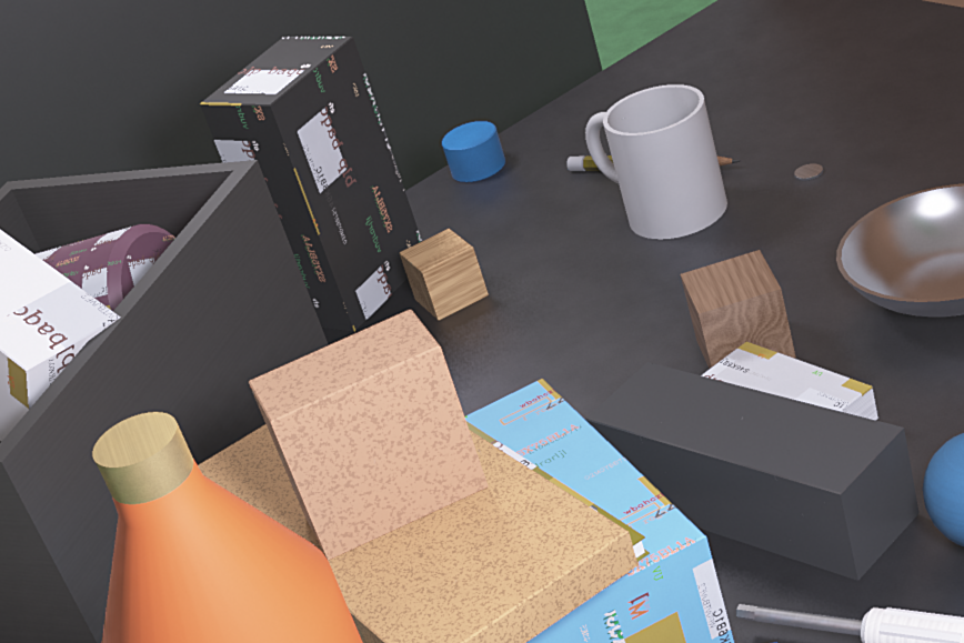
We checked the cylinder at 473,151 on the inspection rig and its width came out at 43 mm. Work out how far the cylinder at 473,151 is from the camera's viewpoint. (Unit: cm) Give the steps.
True span = 4.3 cm (as stated)
Endpoints: (448, 160), (500, 143)
Apparent span = √((500 − 448)² + (160 − 143)²) = 55 px
Focal length ≈ 1790 px
Depth = focal length × true span ÷ apparent span = 1790 × 4.3 ÷ 55 = 139.9 cm
